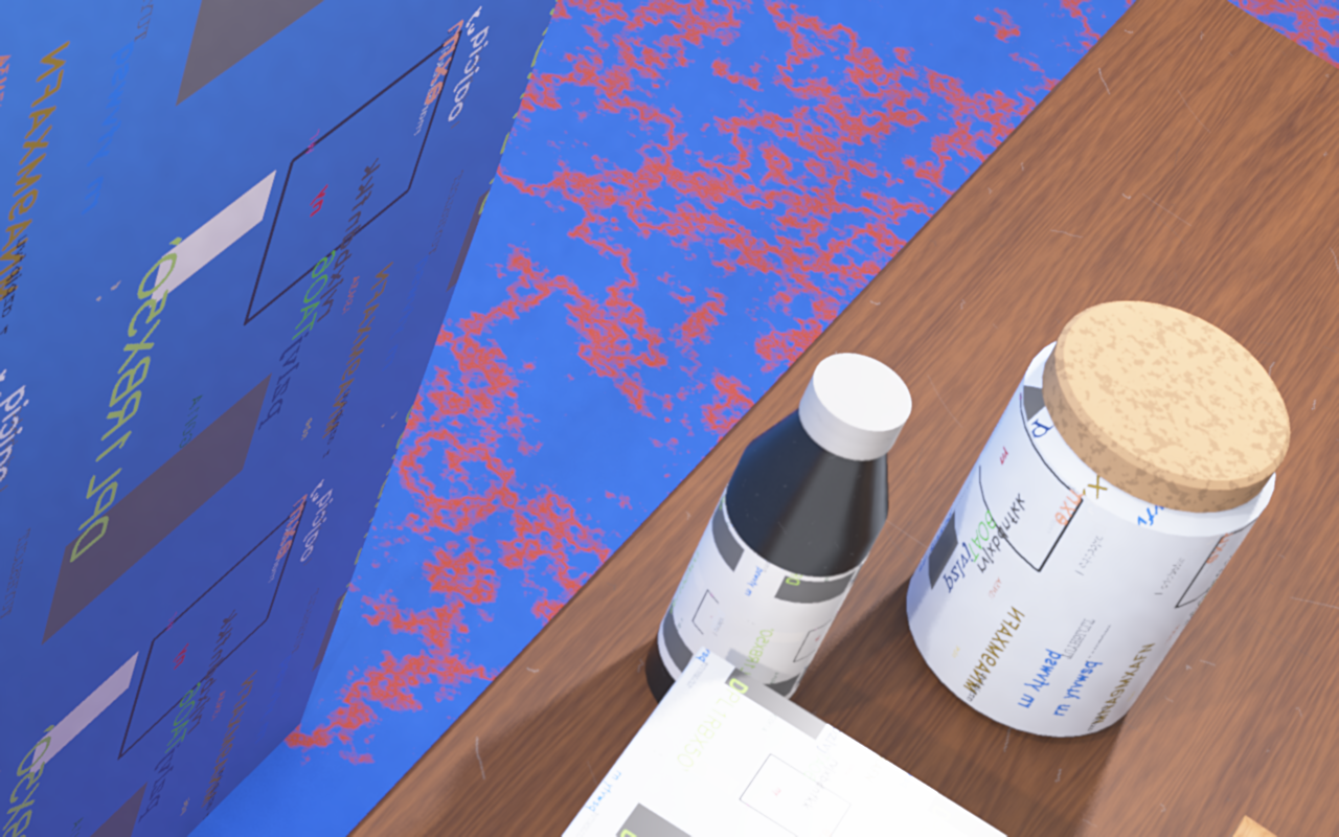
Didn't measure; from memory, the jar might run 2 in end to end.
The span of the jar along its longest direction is 6 in.
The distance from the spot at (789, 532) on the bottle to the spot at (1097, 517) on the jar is 4 in.
